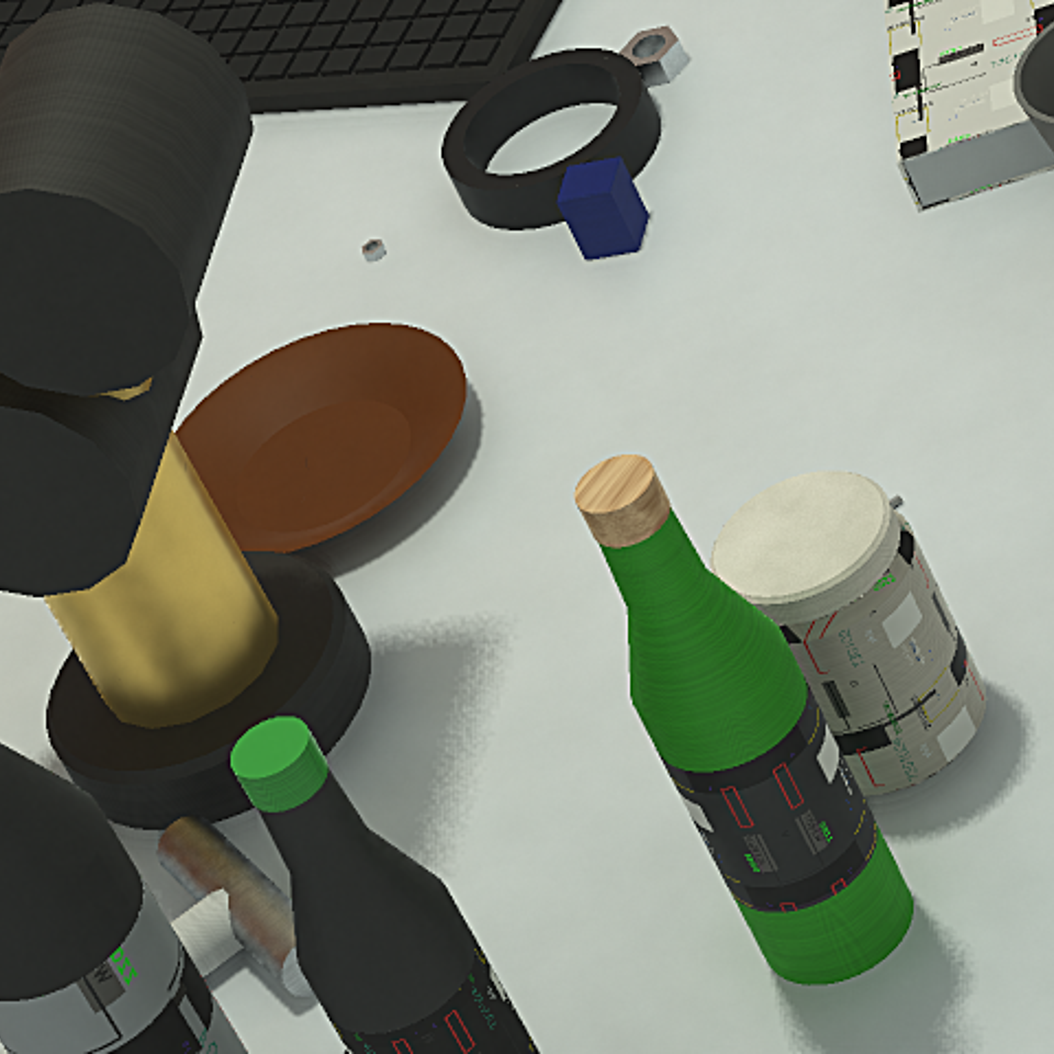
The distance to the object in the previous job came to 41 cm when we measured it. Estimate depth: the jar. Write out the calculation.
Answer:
Real size ≈ 6.2 cm
Opposite edges: (800, 665), (932, 575)
Size in pixels = √((932 − 800)² + (665 − 575)²) = 160 px
Focal length ≈ 5890 px
Distance from the camera = focal length × real size ÷ size in pixels = 5890 × 6.2 ÷ 160 = 228.2 cm
